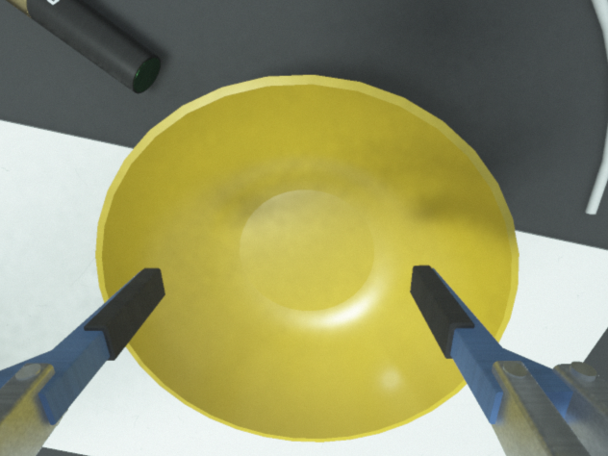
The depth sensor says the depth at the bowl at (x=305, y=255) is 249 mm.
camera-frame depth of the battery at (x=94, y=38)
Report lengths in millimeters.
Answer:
186 mm
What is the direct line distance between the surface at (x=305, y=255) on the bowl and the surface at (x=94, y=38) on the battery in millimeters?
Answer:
186 mm
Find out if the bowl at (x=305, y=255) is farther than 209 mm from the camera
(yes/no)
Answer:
yes
